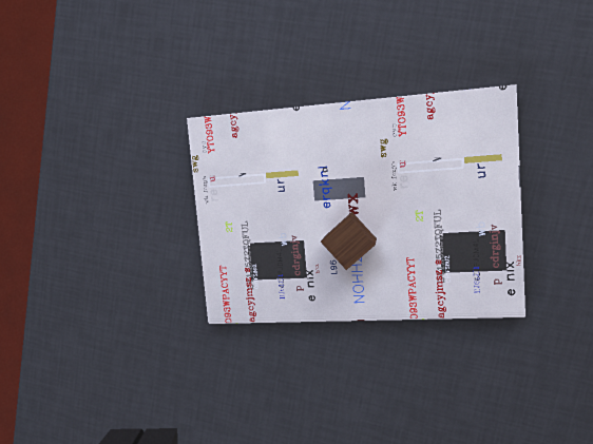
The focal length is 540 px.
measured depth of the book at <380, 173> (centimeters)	32.9
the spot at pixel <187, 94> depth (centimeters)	35.6
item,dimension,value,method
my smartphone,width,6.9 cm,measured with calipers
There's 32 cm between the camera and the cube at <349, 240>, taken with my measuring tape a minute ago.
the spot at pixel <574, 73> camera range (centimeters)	31.6
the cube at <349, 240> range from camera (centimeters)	32
